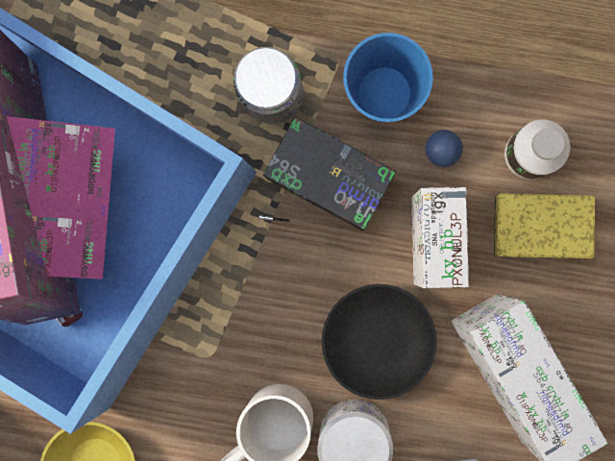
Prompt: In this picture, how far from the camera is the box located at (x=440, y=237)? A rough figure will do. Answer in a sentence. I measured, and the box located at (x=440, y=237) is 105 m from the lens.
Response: That 105 m doesn't fit this picture. I'd estimate 105cm.

